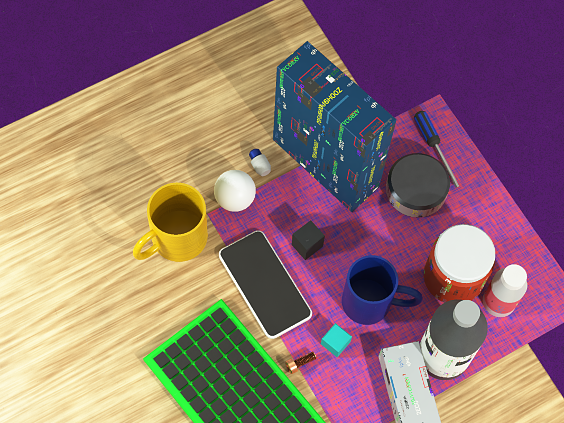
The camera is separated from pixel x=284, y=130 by 5.5 feet.
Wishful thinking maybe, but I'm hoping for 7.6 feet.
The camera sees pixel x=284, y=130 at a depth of 5.5 feet.
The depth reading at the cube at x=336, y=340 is 5.2 feet.
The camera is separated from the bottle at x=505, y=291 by 5.1 feet.
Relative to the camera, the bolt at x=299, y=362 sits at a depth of 5.2 feet.
